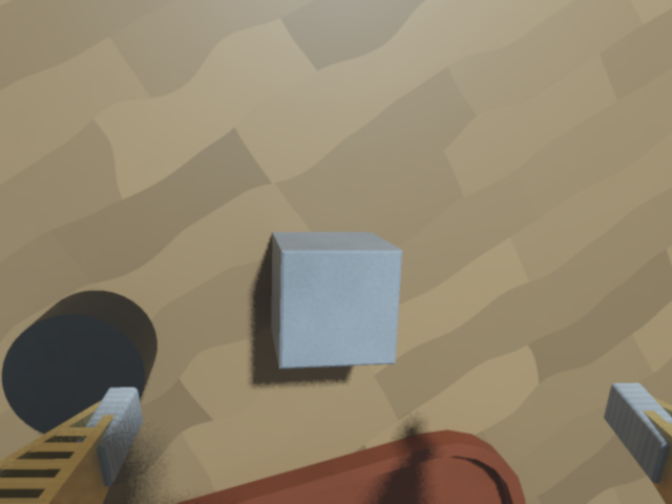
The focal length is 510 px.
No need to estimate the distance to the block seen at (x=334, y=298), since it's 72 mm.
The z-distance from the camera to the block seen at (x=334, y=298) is 72 mm.
